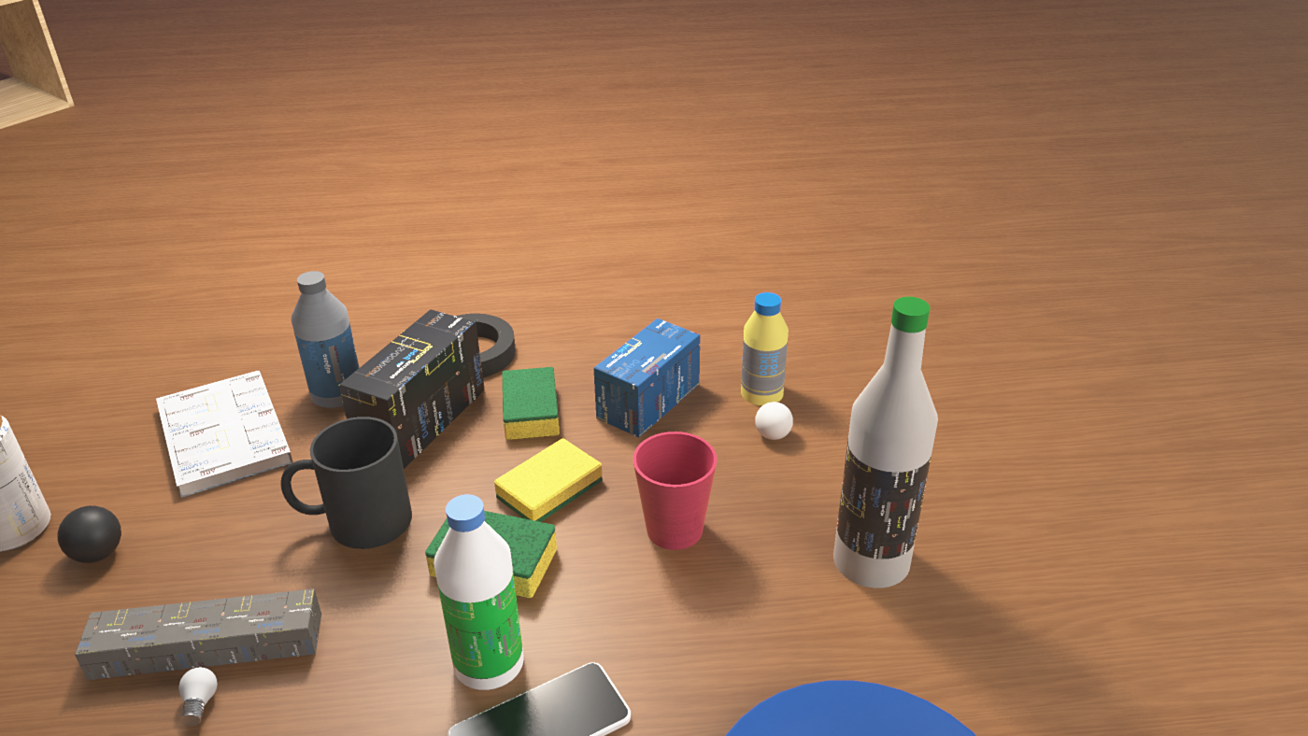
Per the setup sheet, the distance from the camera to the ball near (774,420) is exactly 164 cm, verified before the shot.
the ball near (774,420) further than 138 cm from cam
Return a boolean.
true
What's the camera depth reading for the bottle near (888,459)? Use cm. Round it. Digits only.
129
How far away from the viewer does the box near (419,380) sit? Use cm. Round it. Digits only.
160
